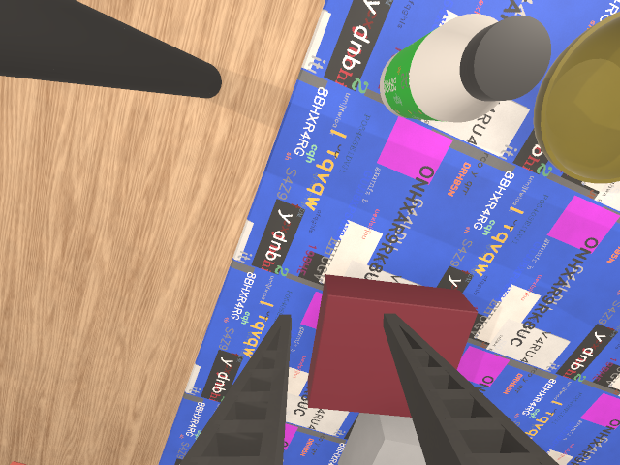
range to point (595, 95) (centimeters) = 25.5
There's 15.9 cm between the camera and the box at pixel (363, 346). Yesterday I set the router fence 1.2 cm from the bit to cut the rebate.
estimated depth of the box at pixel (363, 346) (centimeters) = 15.9
